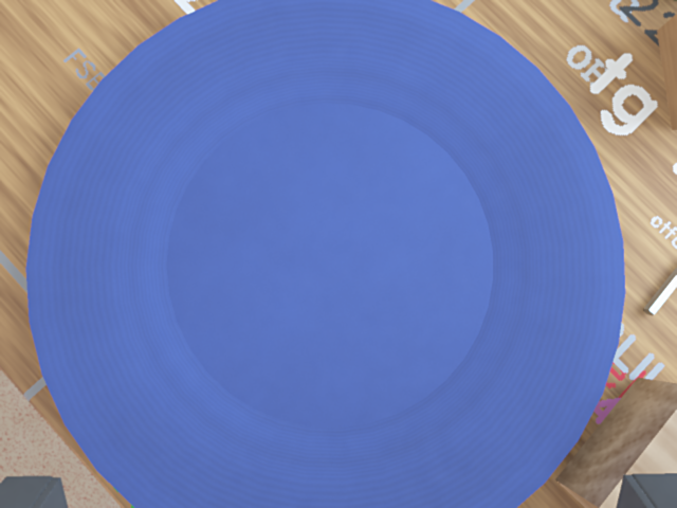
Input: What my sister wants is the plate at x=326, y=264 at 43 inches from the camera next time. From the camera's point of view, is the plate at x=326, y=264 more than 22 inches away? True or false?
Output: False.
